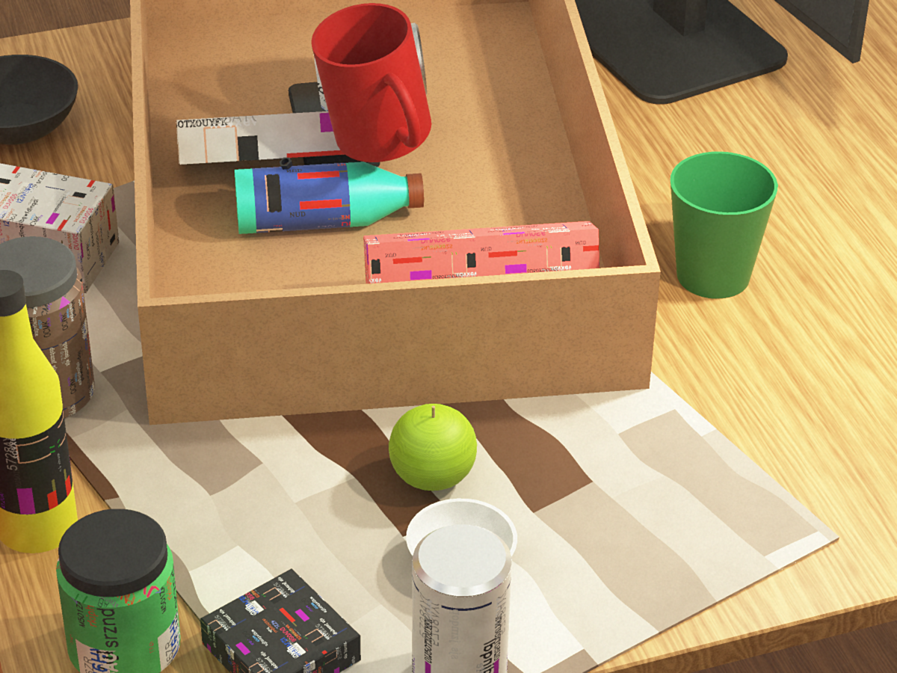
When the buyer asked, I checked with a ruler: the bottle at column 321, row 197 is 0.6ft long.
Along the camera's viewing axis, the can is 5.3ft out.
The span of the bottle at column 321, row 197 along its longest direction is 0.6ft.
